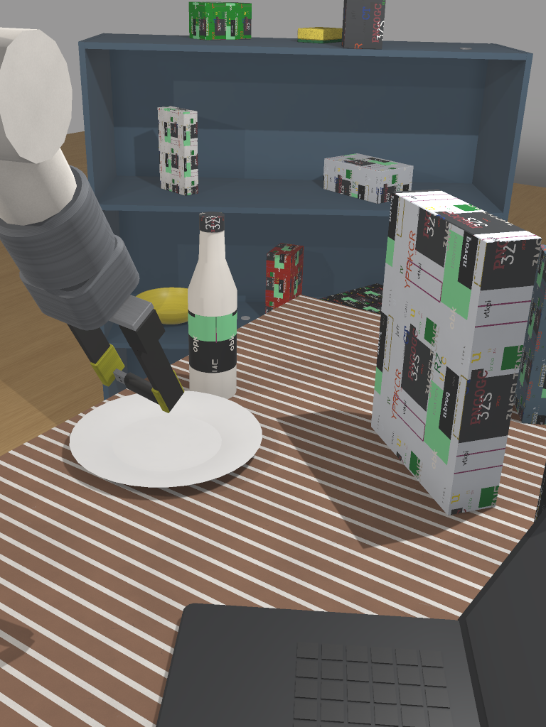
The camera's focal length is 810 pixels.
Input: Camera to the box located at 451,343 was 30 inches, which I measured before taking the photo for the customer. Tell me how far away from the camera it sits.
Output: 30 inches
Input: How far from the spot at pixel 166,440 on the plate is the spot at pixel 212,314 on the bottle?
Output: roughly 6.3 inches
